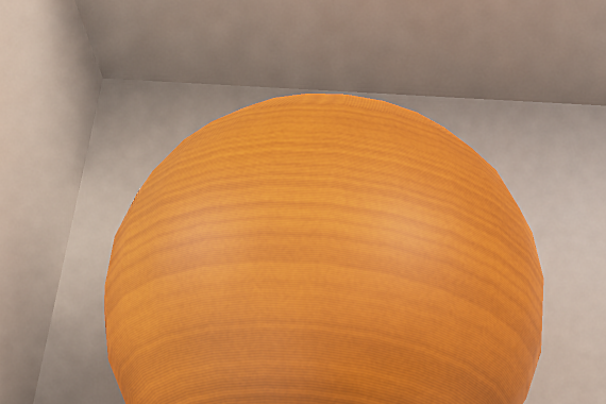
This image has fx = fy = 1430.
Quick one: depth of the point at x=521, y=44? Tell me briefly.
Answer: Seen from the camera, the point at x=521, y=44 lies at a depth of 317 mm.
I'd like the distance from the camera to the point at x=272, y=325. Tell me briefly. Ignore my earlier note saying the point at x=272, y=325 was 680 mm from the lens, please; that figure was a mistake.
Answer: The depth of the point at x=272, y=325 is 230 mm.
